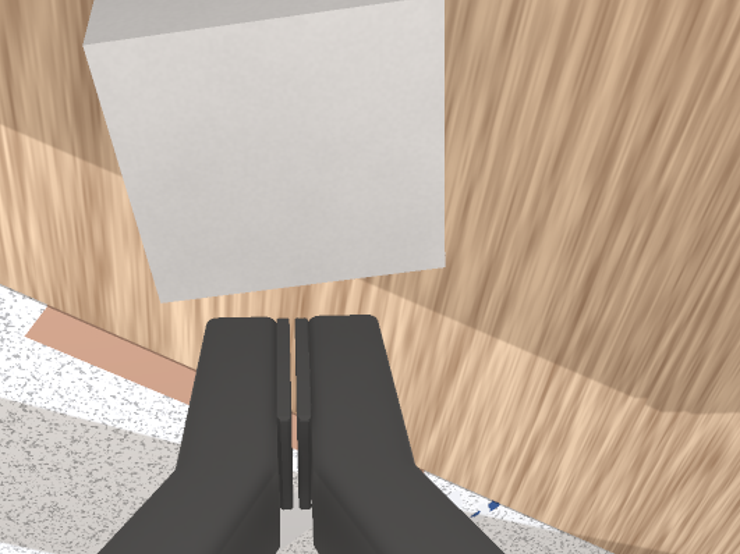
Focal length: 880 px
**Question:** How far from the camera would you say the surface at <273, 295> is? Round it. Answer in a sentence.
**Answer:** In camera coordinates, the surface at <273, 295> has a depth of 0.19 m.

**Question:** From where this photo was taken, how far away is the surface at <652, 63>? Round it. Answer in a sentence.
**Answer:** The surface at <652, 63> has a depth from the camera of 0.17 m.

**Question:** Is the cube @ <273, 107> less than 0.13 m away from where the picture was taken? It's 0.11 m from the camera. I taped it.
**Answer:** Yep

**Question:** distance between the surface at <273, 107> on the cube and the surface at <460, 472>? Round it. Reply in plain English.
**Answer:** Straight-line distance, the surface at <273, 107> on the cube to the surface at <460, 472>: 0.16 m.

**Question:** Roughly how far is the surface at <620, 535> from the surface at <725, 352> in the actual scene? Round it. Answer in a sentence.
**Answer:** The Euclidean distance from the surface at <620, 535> to the surface at <725, 352> measures 0.08 m.

